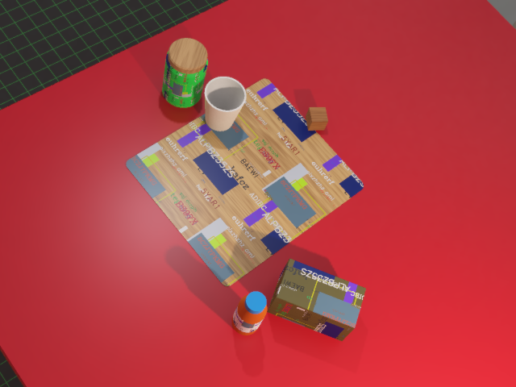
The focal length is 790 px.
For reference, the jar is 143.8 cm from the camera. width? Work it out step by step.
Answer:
Depth = 143.8 cm, as given
Edges: (164, 69), (205, 76)
Apparent size = sqrt((205 - 164)^2 + (76 - 69)^2) = 42 px
Physical size = depth * apparent size / focal length = 143.8 * 42 / 790 = 7.6 cm
